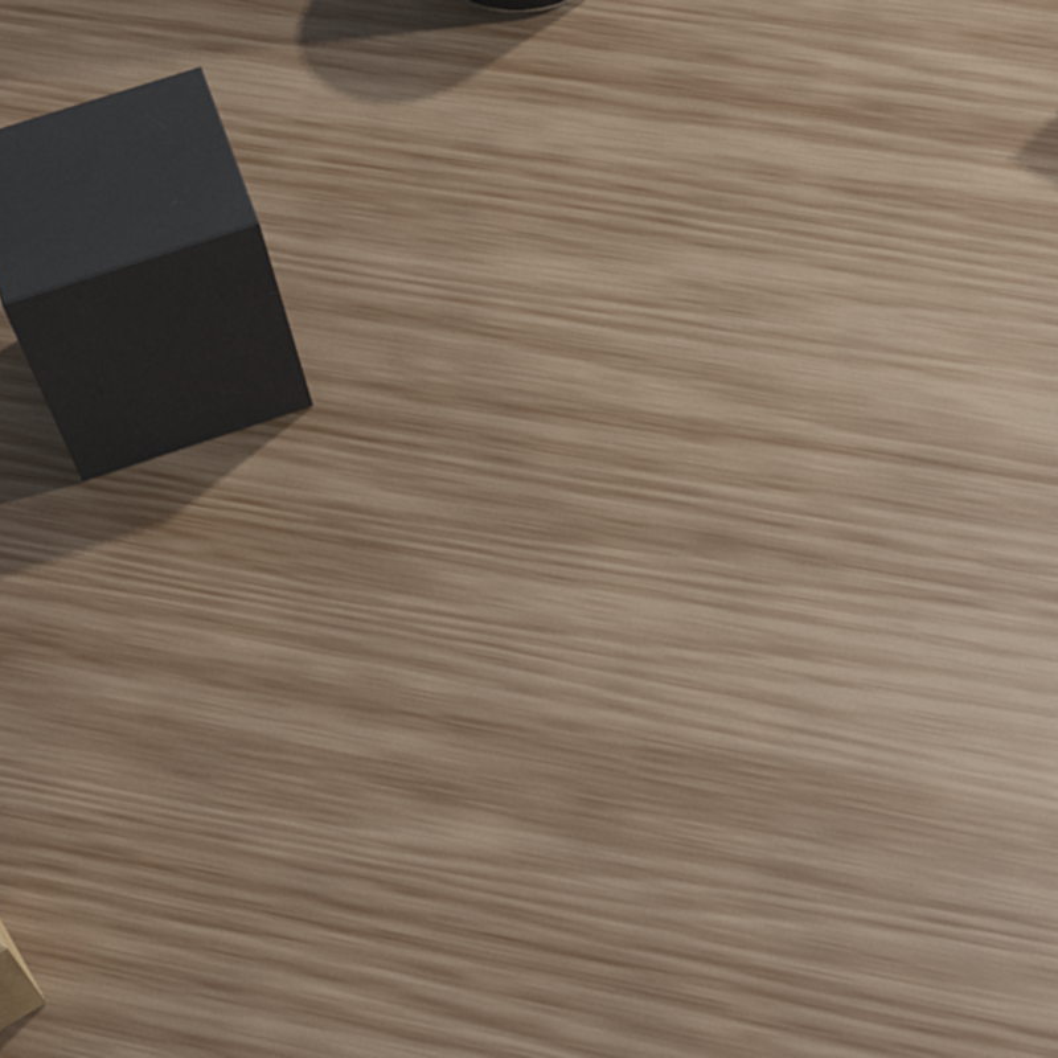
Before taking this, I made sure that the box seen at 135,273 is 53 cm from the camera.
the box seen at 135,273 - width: 5.9 cm.
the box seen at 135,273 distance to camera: 53 cm.
